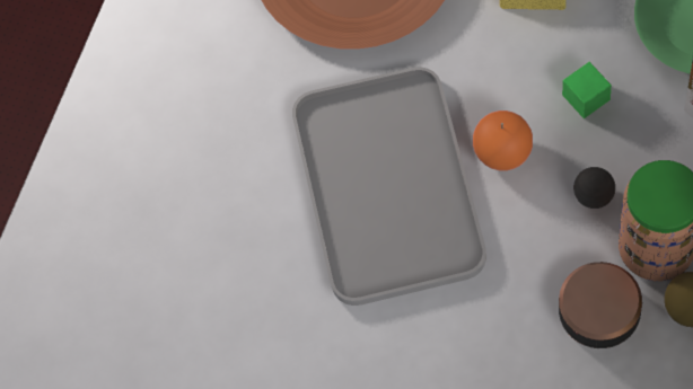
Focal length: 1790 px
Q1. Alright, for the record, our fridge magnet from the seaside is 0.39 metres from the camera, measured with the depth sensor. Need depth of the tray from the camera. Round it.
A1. 1.9 metres

